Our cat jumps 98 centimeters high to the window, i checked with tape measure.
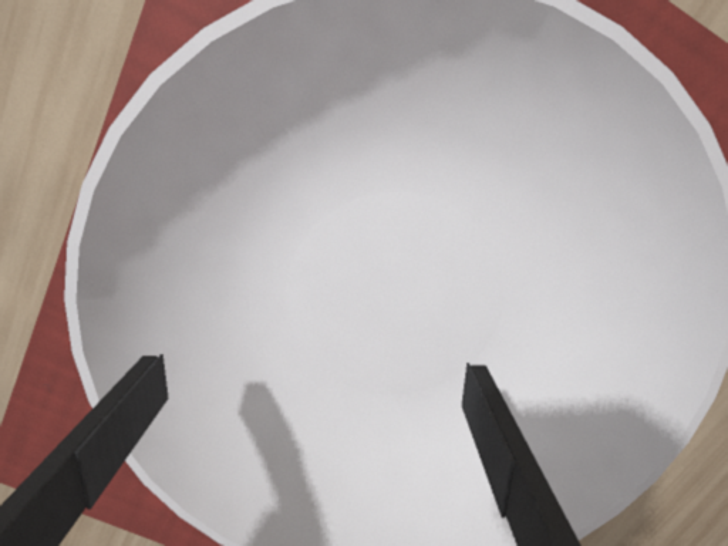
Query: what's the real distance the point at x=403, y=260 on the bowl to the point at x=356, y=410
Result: about 6.4 centimeters
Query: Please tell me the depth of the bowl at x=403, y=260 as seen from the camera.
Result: about 15.3 centimeters
